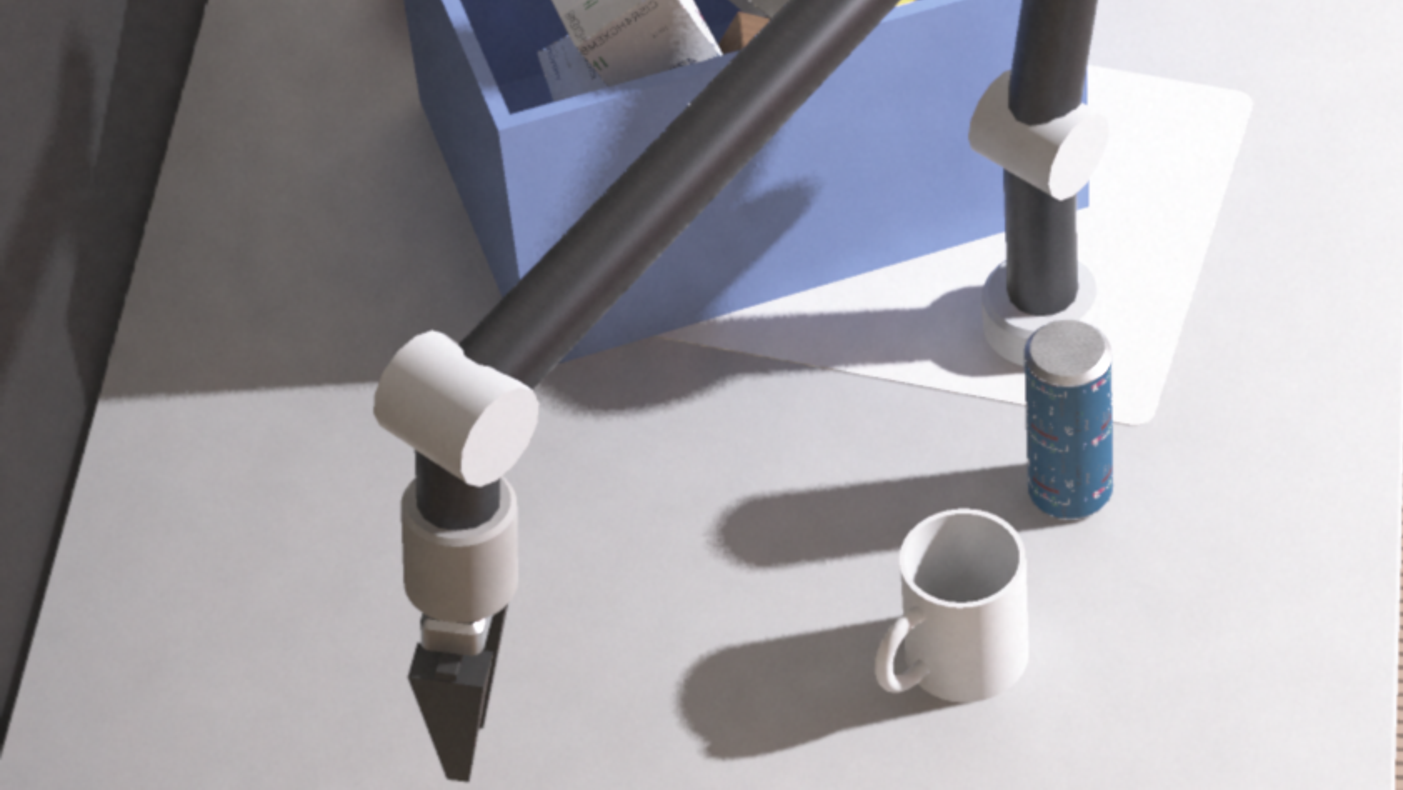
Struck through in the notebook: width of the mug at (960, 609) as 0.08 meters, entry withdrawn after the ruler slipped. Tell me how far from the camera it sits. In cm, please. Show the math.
Real span ≈ 7.4 cm
Opposite edges: (901, 596), (1025, 614)
Apparent span = √((1025 - 901)² + (614 - 596)²) = 125 px
Focal length ≈ 4770 px
Depth = focal length · real span / apparent span = 4770 · 7.4 / 125 = 282.4 cm
